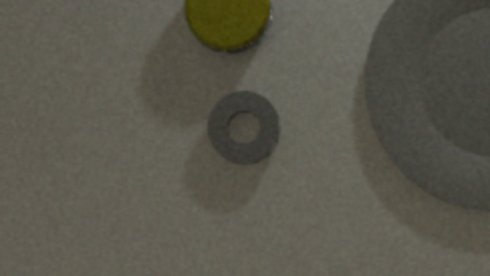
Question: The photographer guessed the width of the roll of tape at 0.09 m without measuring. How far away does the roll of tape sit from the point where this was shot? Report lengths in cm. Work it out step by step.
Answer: Physical size ≈ 6.9 cm
Endpoints: (208, 127), (279, 127)
Size in pixels = 279 - 208 = 71 px
Focal length ≈ 2650 px
Depth = focal length * physical size / size in pixels = 2650 * 6.9 / 71 = 257.5 cm
